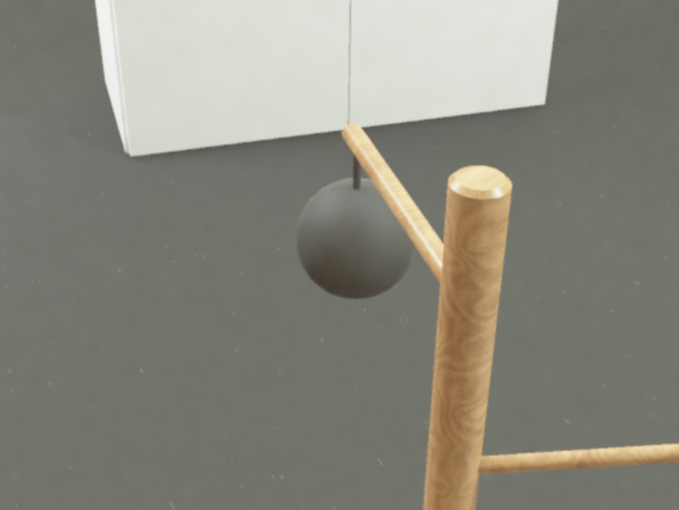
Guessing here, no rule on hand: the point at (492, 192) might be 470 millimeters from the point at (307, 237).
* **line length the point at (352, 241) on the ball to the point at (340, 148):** 723 millimeters.
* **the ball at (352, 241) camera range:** 440 millimeters.
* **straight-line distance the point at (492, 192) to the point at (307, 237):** 148 millimeters.
